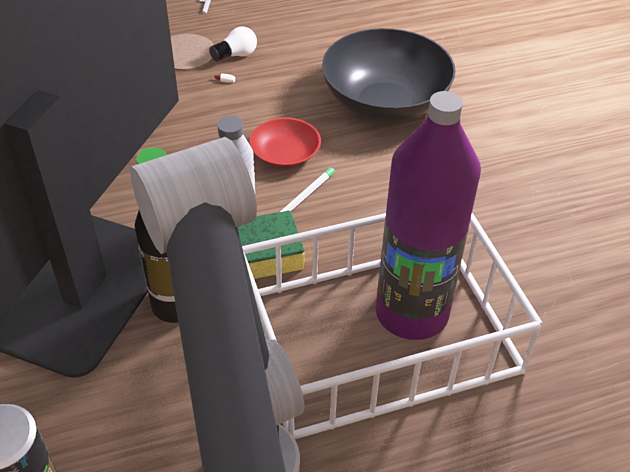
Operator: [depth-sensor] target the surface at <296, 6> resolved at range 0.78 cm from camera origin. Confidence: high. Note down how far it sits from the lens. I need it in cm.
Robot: Roughly 144.2 cm. The 0.78 cm figure must have the wrong number or unit.
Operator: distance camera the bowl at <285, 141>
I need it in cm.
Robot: That's 119.5 cm.
